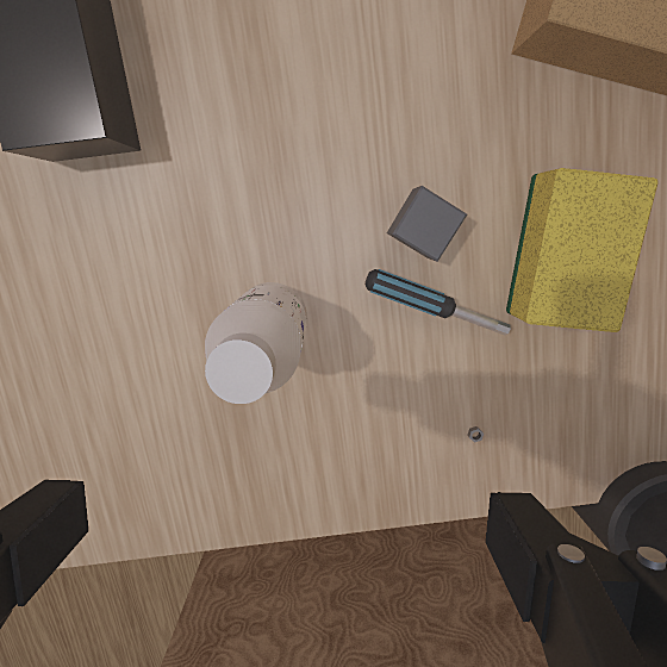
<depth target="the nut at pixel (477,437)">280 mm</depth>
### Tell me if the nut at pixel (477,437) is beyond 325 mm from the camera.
no

